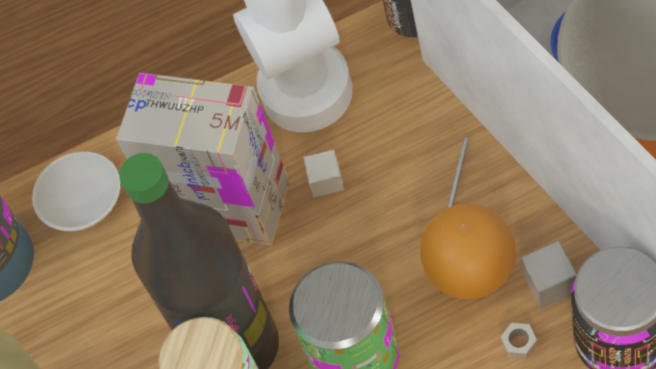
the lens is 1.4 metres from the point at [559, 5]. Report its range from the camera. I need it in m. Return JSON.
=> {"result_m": 1.4}
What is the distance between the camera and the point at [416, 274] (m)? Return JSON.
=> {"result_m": 1.3}
